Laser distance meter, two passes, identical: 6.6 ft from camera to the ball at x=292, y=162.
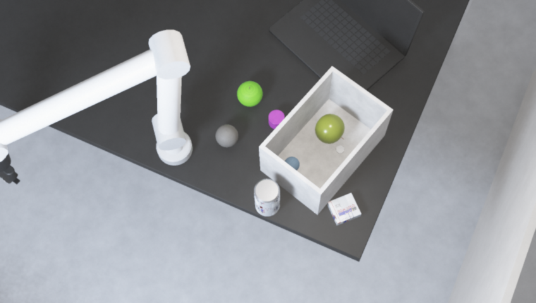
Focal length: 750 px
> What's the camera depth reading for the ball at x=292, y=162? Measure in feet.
6.6 ft.
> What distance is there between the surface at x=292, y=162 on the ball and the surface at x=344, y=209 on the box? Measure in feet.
0.6 ft.
